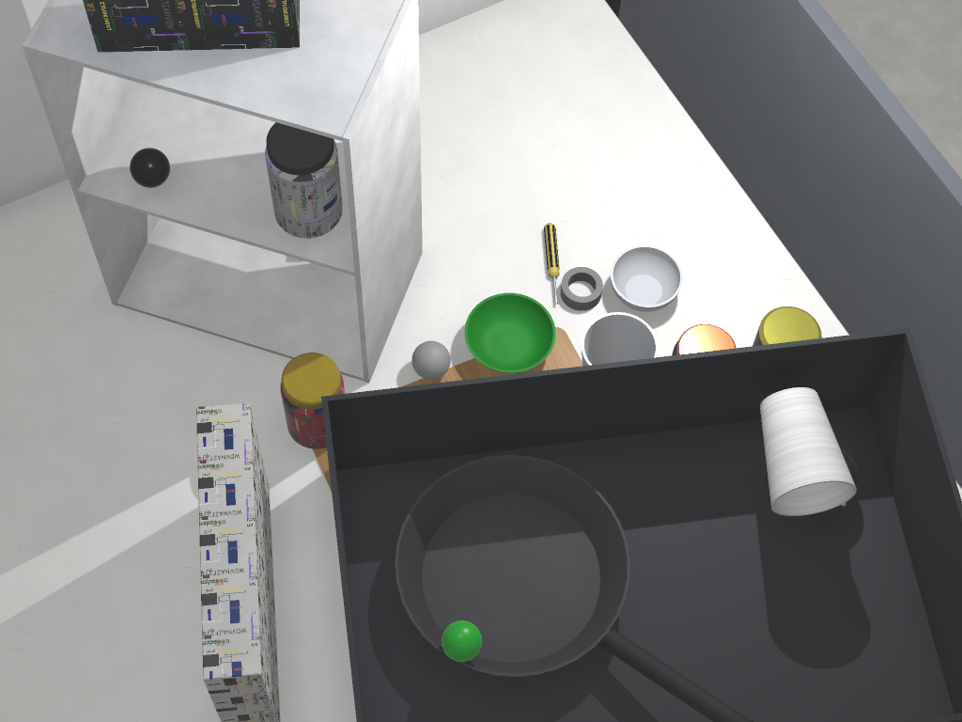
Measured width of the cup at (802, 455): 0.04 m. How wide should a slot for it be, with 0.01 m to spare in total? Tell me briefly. That would be 0.05 m.
